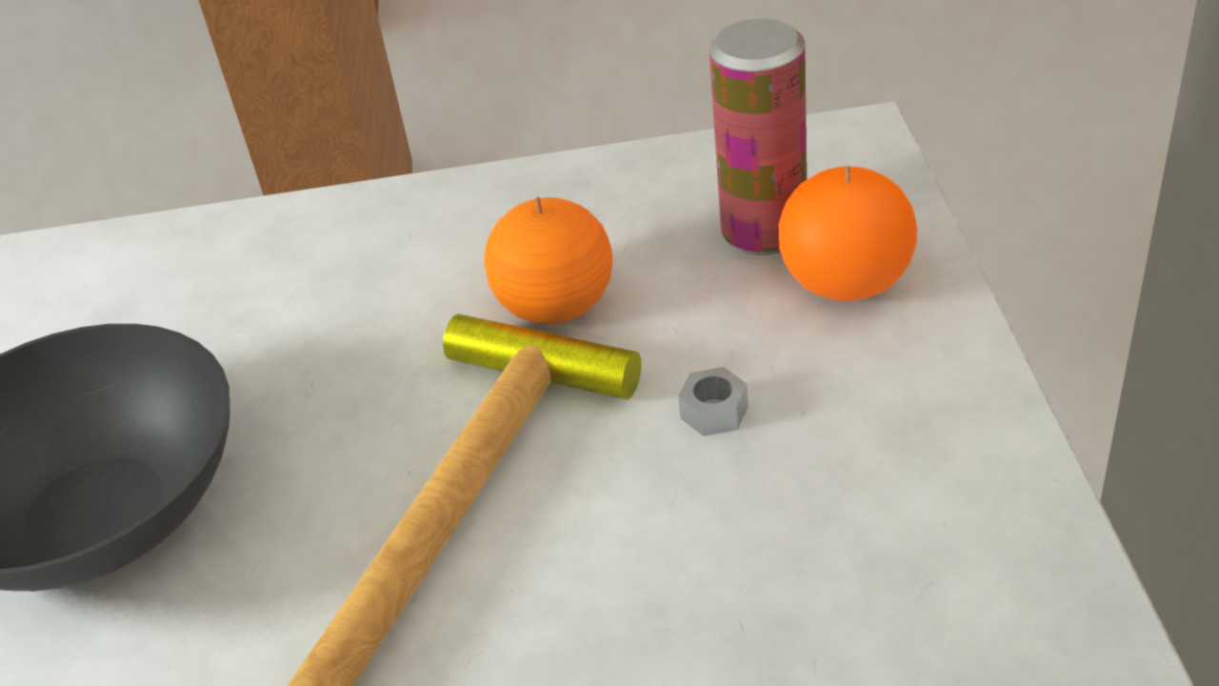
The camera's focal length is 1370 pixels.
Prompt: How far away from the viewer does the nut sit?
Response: 73.7 cm.

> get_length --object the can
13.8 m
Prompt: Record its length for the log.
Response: 13.8 m can't be right. It looks like about 13.8 cm.

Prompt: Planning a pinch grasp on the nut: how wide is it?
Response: 3.6 cm.

